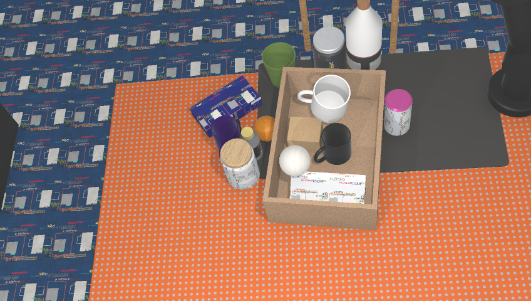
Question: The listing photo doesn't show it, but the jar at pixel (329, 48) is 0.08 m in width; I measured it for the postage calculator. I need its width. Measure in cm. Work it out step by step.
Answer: Real size = 8.0 cm (your figure)
There's nothing to calculate: the width is 8.0 cm.
